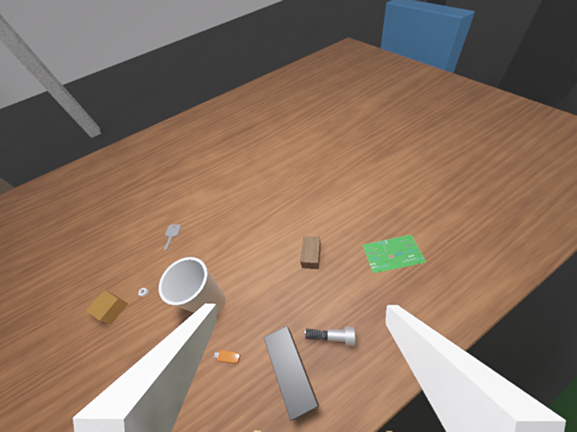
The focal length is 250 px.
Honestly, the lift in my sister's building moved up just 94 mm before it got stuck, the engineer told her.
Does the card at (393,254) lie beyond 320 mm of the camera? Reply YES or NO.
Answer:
YES
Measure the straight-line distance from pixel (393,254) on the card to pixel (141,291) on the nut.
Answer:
The vector from pixel (393,254) on the card to pixel (141,291) on the nut has a length of 442 mm.
